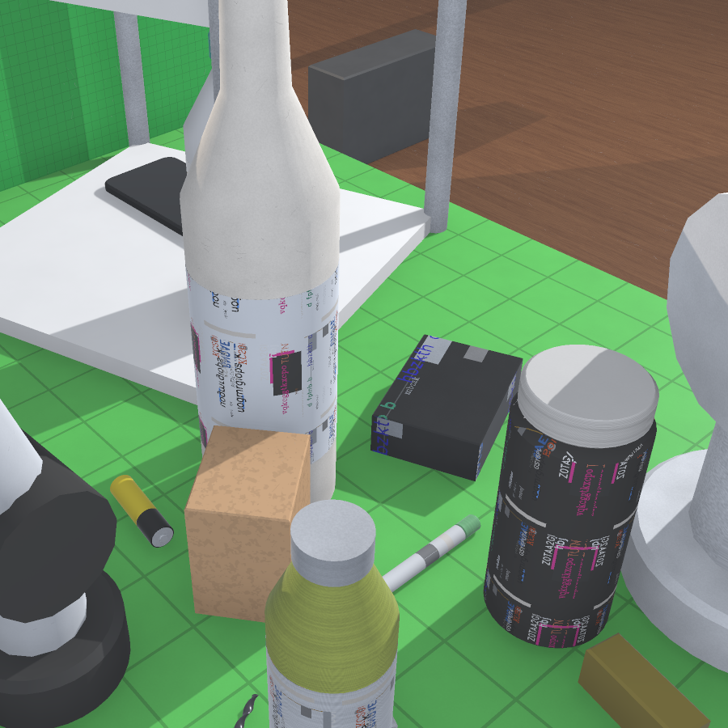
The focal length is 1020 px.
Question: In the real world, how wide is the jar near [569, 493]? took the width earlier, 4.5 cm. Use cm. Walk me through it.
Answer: Actual size ≈ 4.5 cm (from the question)
So the width is 4.5 cm.
